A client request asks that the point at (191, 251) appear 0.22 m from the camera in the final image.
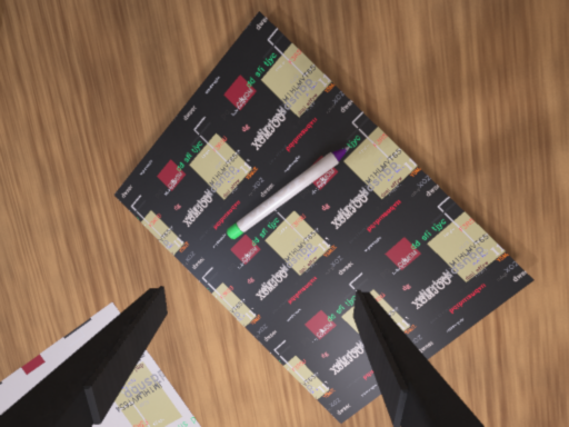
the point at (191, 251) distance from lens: 0.183 m.
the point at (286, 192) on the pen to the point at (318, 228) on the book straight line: 0.031 m.
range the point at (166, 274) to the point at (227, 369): 0.087 m.
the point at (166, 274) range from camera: 0.203 m.
